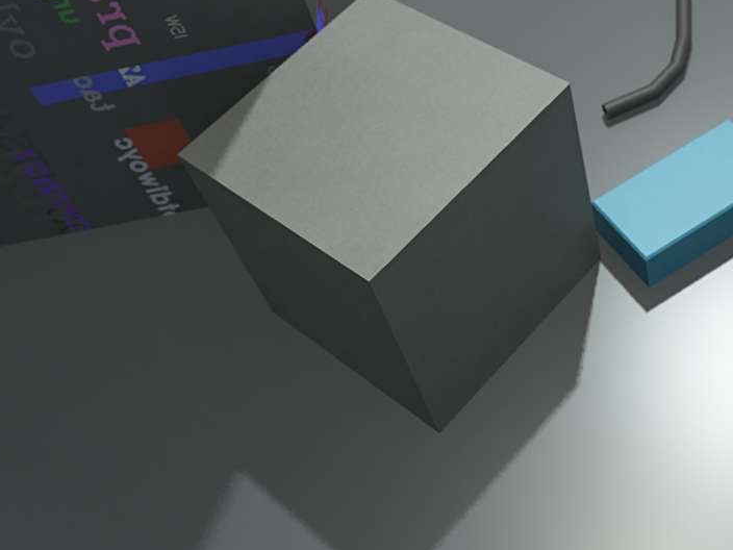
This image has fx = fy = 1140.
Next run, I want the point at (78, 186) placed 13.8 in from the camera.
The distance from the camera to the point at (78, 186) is 10.4 in.
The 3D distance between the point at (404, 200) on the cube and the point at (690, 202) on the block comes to 2.6 in.
